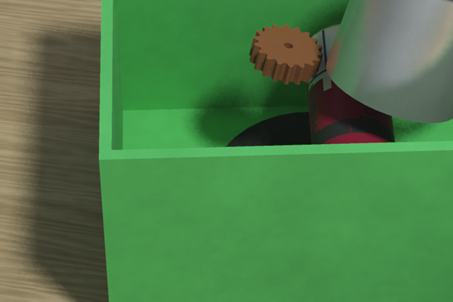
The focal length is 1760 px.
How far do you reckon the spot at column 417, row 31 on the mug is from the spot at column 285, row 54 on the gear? 11 cm
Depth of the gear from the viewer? 111.5 cm
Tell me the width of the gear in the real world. 4.5 cm
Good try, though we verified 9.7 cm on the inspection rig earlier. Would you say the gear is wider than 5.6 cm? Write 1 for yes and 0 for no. 1
